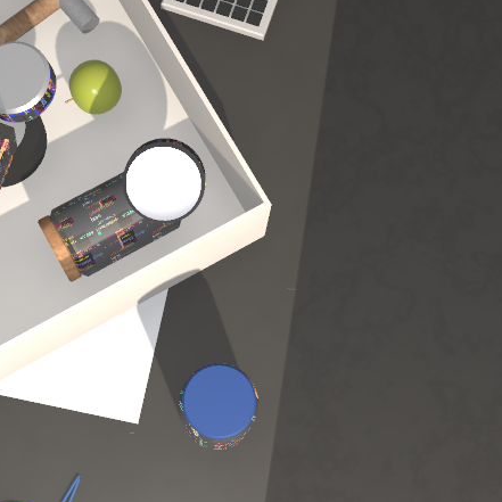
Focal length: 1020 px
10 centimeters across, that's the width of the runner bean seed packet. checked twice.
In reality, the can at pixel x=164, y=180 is 8 centimeters wide.
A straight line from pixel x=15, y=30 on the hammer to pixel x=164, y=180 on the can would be 30 centimeters long.
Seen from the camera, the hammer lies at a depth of 120 centimeters.
